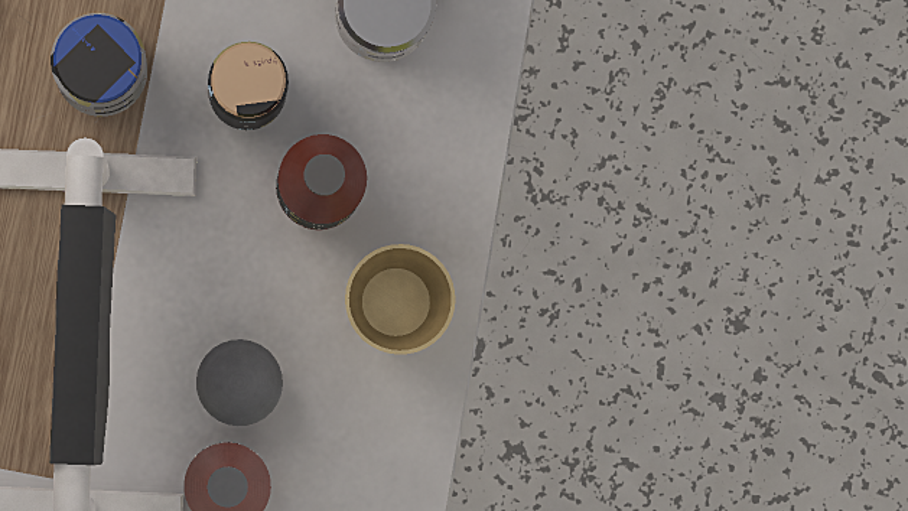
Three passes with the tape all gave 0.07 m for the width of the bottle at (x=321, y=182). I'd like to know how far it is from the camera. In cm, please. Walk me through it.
Physical size ≈ 7.0 cm, as given
Edge pixels: (276, 181), (365, 181)
Size in the image = 365 - 276 = 89 px
Focal length ≈ 5130 px
Depth = focal length * physical size / size in the image = 5130 * 7.0 / 89 = 403.5 cm
